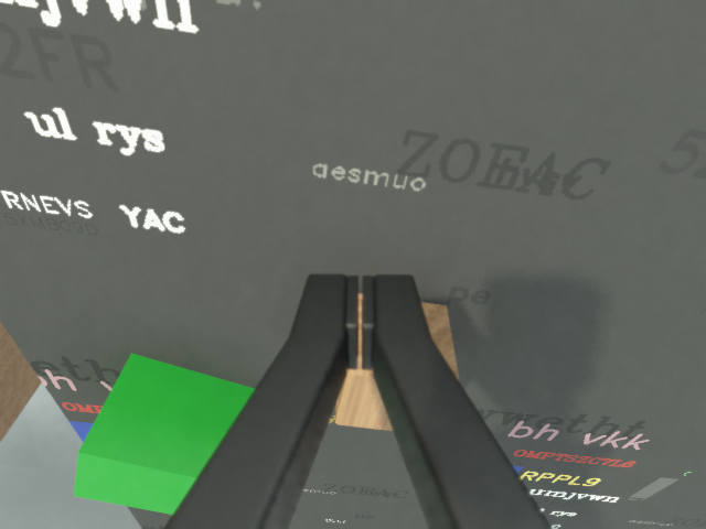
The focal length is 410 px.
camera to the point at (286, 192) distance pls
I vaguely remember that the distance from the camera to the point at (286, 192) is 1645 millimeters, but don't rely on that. Approximately 136 millimeters.
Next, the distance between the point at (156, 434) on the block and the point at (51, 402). 2497 millimeters
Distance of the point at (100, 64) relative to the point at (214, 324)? I get 109 millimeters.
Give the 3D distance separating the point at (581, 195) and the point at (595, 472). Around 228 millimeters.
